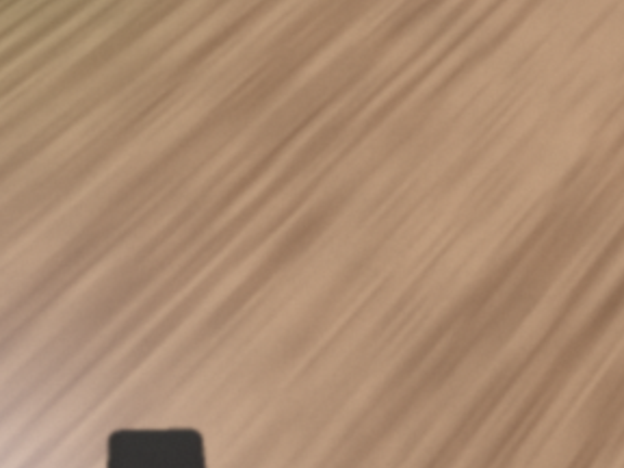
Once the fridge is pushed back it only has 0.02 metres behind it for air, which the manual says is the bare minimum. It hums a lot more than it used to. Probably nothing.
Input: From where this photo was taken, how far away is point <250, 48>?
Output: 0.184 metres, roughly.
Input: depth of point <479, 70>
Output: I'd estimate 0.199 metres.
